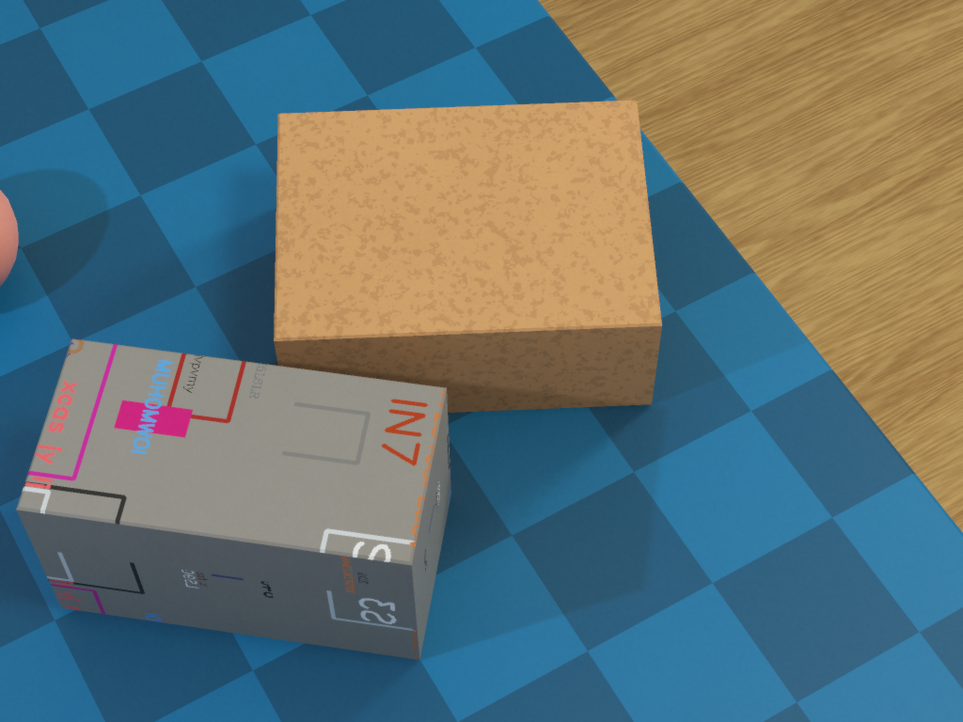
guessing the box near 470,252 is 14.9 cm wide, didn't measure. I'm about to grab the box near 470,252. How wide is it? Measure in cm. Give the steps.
Distance from the camera ~ 66.6 cm
Edge pixels: (275, 266), (652, 252)
Size in the image = sqrt((652 - 275)**2 + (266 - 252)**2) = 377 px
Focal length ~ 1900 px
Real size = distance from the camera * size in the image / focal length = 66.6 * 377 / 1900 = 13.2 cm
